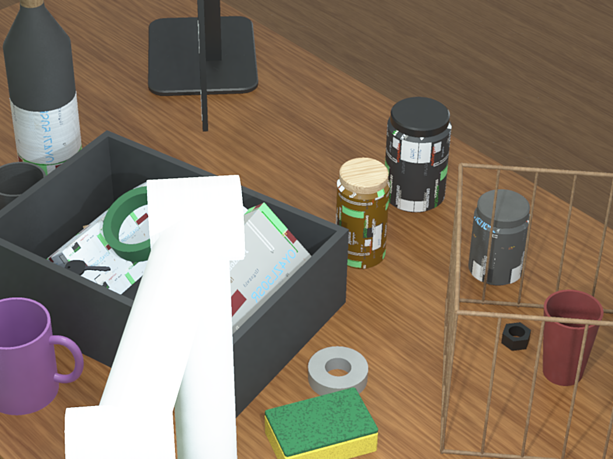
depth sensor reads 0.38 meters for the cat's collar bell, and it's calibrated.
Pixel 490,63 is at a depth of 3.66 meters.
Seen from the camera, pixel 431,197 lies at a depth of 1.99 meters.
